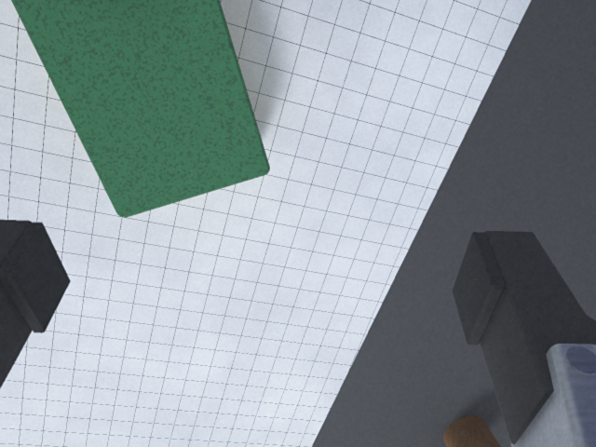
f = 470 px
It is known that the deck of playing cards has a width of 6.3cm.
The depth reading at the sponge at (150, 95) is 15.4cm.
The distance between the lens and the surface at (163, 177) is 16.6cm.
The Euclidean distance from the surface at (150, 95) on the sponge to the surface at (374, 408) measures 22.5cm.
